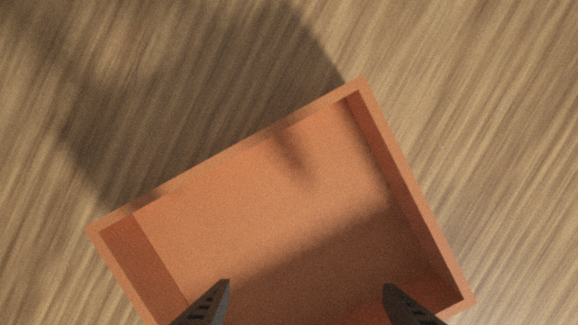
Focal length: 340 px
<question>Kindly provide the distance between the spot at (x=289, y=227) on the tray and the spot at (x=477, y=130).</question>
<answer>10.7 centimetres</answer>
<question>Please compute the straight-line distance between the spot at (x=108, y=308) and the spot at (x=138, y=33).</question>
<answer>14.1 centimetres</answer>
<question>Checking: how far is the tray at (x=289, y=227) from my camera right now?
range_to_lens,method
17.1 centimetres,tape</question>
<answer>17.1 centimetres</answer>
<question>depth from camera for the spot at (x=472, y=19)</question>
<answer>16.3 centimetres</answer>
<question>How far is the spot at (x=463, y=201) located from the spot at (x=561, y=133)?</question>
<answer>6 centimetres</answer>
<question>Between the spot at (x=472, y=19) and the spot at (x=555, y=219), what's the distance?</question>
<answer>11.3 centimetres</answer>
